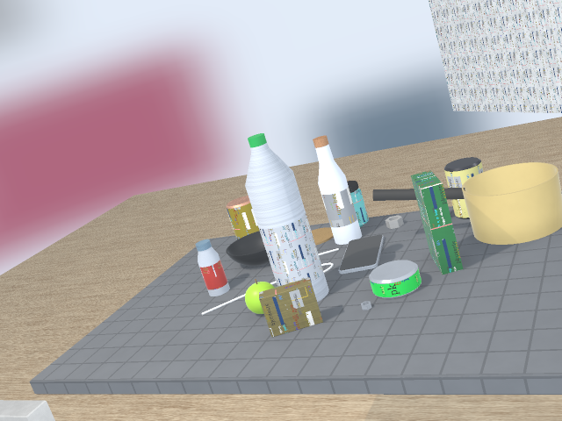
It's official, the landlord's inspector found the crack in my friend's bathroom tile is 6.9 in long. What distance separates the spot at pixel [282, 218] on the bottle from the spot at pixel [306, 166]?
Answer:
approx. 208.5 in
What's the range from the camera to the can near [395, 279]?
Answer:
approx. 44.1 in
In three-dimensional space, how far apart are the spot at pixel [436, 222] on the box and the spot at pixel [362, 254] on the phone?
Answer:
approx. 9.3 in
